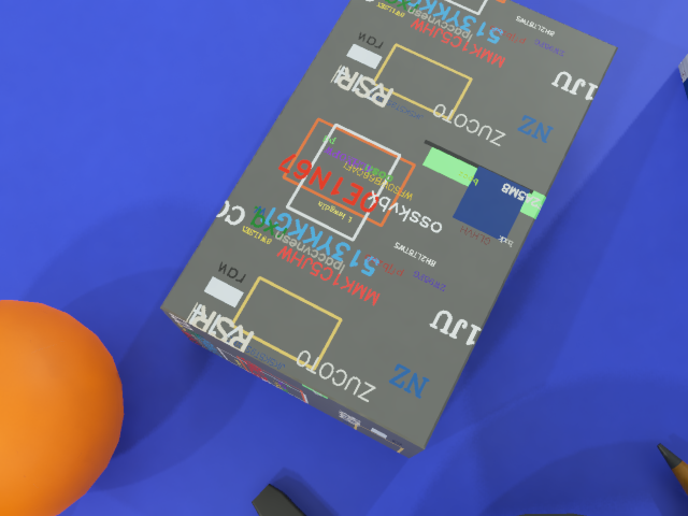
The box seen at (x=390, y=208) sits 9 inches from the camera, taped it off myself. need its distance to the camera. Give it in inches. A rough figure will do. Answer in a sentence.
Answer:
That's 9 inches.
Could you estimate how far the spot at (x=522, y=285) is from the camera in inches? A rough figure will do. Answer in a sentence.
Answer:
The camera is 11 inches from the spot at (x=522, y=285).
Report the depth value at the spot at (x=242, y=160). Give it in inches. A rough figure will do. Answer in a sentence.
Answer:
The camera is 11 inches from the spot at (x=242, y=160).
